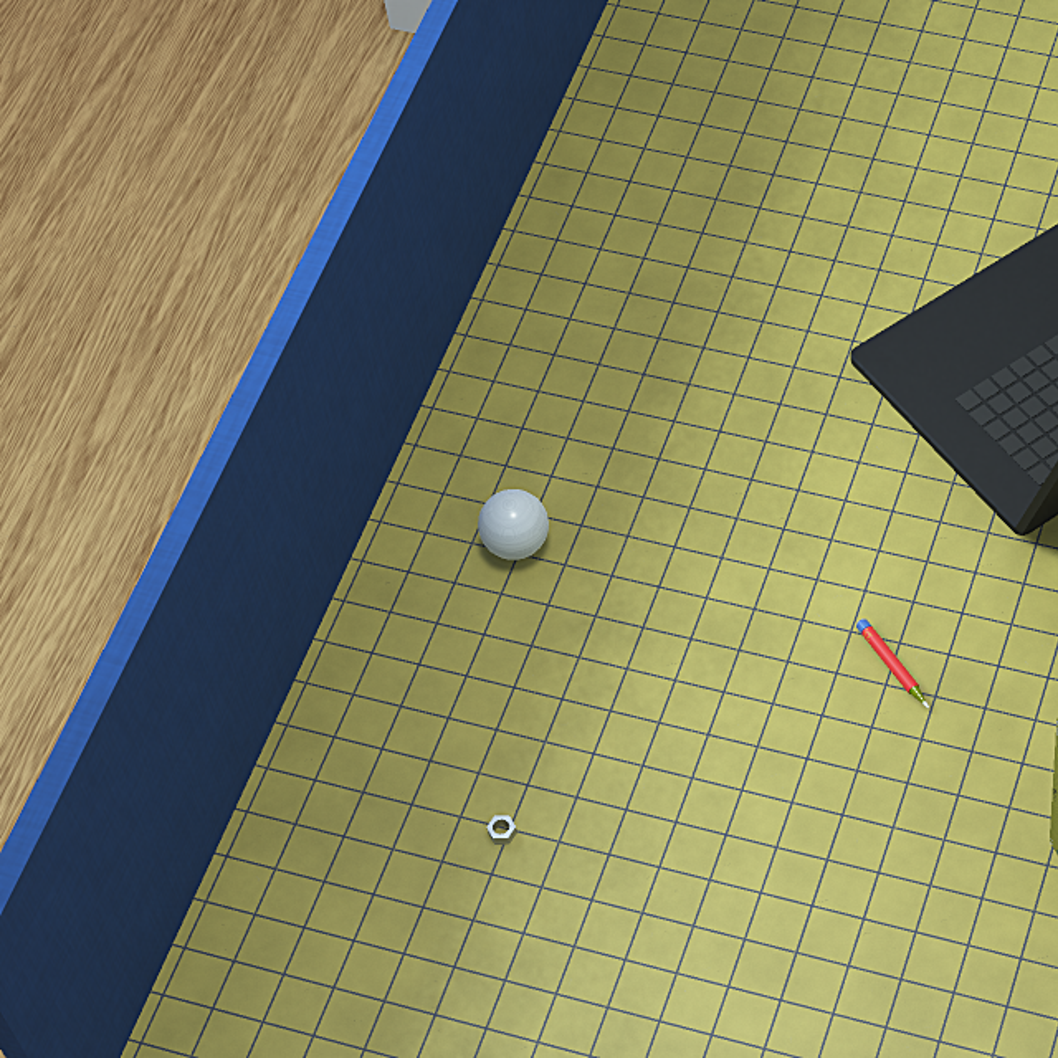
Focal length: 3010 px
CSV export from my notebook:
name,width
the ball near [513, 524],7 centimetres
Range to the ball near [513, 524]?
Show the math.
Physical size ≈ 7.0 cm (from the question)
Edge pixels: (478, 524), (548, 524)
Size in the image = 548 − 478 = 70 px
Distance = focal length × physical size ÷ size in the image = 3010 × 7.0 ÷ 70 = 301.0 cm
